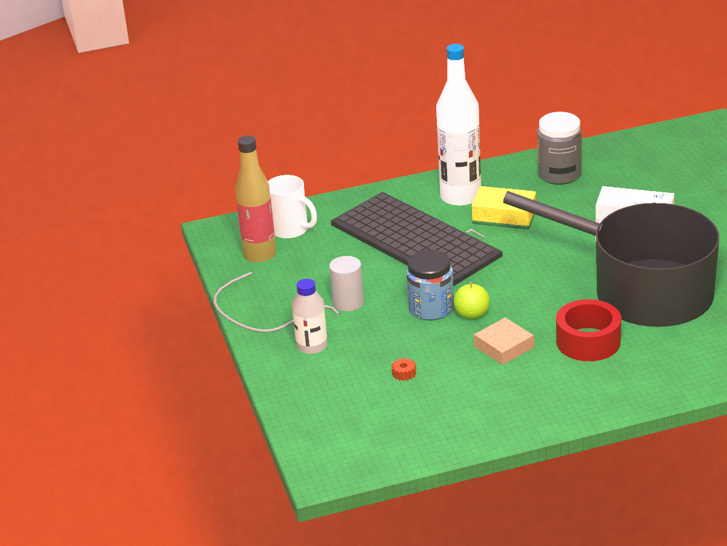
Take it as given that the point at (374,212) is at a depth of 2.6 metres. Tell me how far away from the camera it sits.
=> 2.6 metres
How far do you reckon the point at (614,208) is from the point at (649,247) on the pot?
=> approx. 0.07 metres
